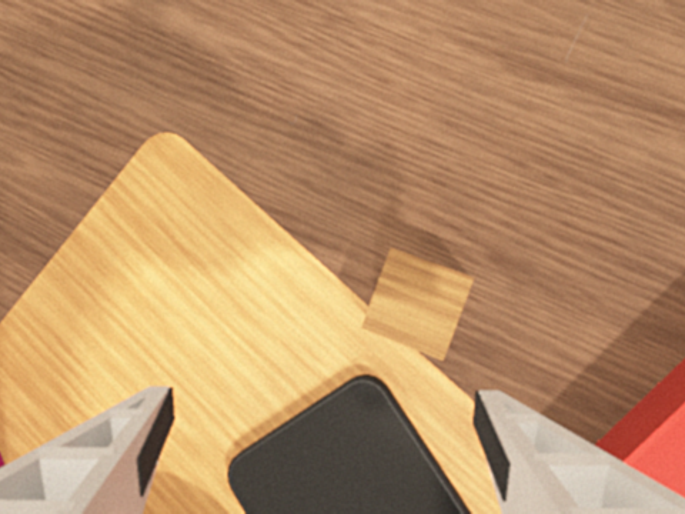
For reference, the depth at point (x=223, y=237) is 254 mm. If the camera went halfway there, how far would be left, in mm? 127 mm
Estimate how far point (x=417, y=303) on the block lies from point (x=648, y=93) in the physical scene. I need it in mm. 114 mm
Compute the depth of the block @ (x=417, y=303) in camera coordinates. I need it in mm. 209 mm
